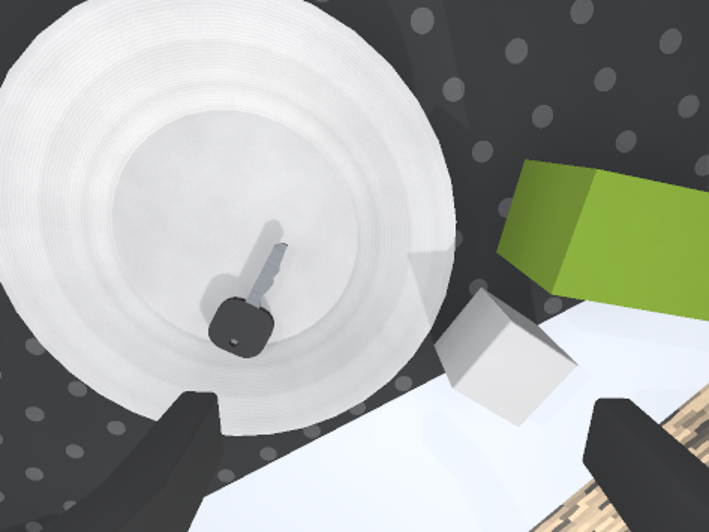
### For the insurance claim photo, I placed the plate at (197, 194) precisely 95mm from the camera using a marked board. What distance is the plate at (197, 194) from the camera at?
95mm

